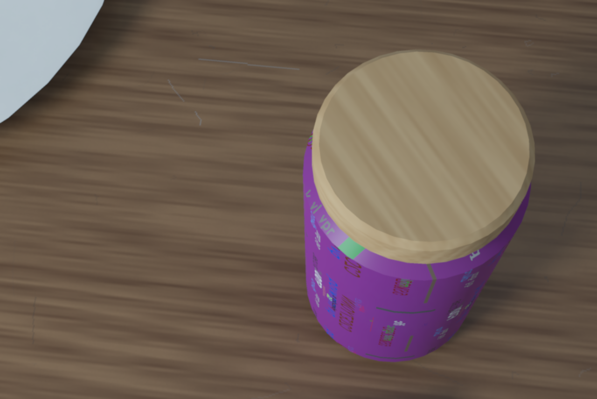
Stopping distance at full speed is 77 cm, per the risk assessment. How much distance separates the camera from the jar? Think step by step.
Actual span ≈ 6.5 cm
Opposite edges: (303, 168), (510, 241)
Span in pixels = √((510 - 303)² + (241 - 168)²) = 219 px
Focal length ≈ 930 px
Distance = focal length · actual span / span in pixels = 930 · 6.5 / 219 = 27.6 cm
